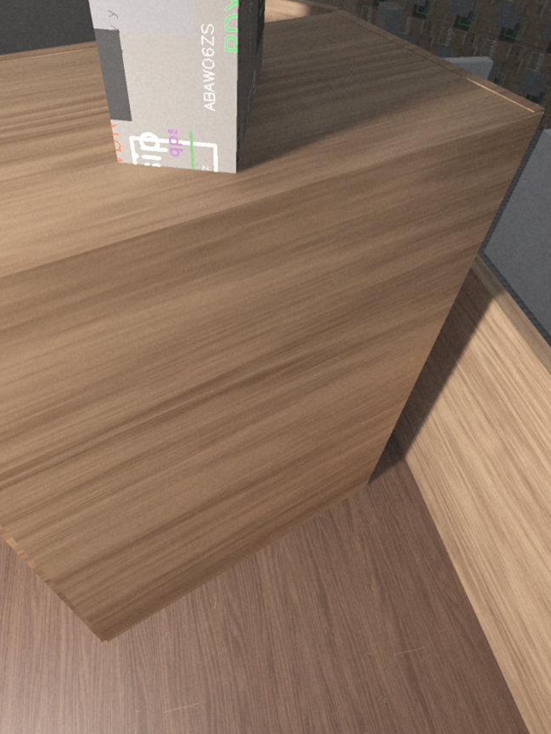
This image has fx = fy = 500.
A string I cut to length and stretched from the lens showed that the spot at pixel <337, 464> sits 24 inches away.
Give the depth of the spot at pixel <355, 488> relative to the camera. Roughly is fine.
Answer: 29 inches.
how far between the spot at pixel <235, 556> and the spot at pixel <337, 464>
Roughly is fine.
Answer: 7 inches.
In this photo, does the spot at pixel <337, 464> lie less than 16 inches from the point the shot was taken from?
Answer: No.
